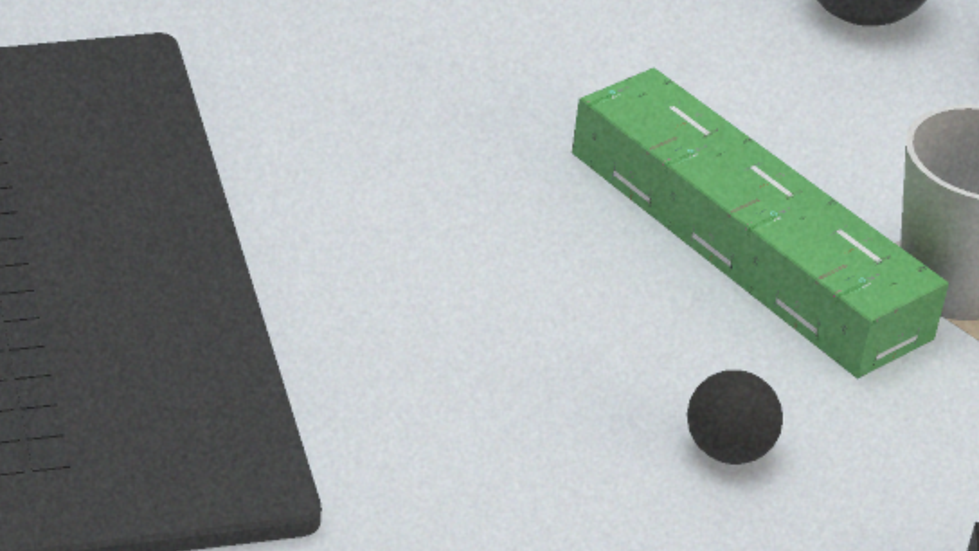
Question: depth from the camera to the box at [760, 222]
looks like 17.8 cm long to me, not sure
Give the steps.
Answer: True span ≈ 19.8 cm
Edges: (588, 95), (921, 344)
Span in pixels = √((921 - 588)² + (344 - 95)²) = 416 px
Focal length ≈ 2550 px
Distance = focal length · true span / span in pixels = 2550 · 19.8 / 416 = 121.4 cm
